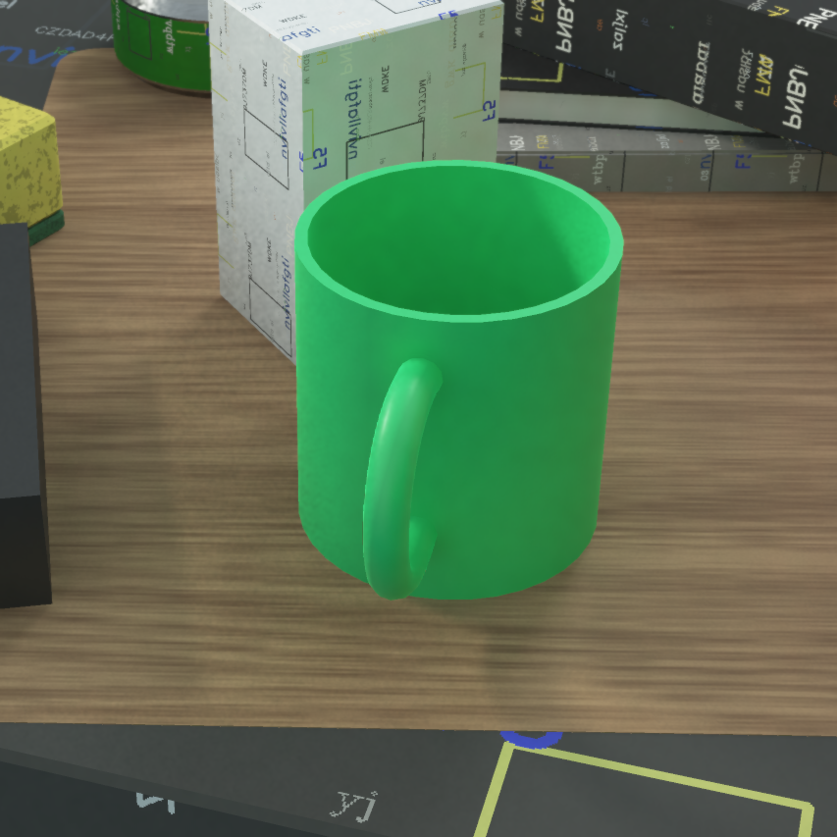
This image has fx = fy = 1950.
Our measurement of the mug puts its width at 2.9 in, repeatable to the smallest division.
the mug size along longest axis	4.3 in
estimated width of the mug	2.9 in
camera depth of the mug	17 in
